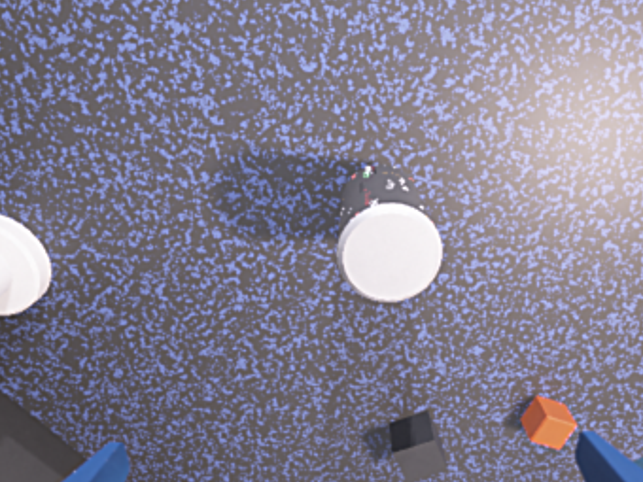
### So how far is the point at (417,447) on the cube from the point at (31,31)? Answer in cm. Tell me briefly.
Somewhere around 46.7cm.

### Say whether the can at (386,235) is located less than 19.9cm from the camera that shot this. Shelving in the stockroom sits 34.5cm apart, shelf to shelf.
no

